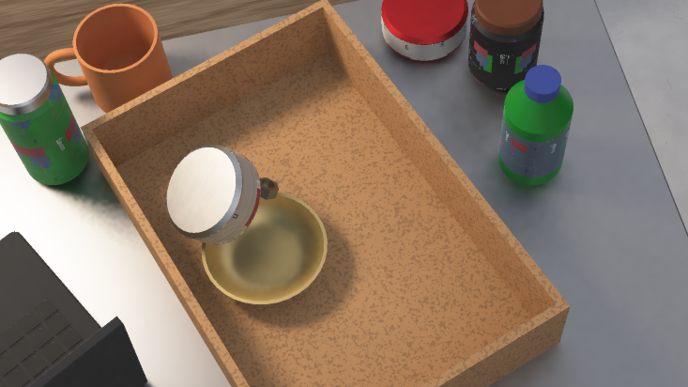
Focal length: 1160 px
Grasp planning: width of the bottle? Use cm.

5.7

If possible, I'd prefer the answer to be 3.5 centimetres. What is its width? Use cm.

5.7

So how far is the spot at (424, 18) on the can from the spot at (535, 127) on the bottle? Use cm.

19.7

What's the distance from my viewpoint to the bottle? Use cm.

99.4

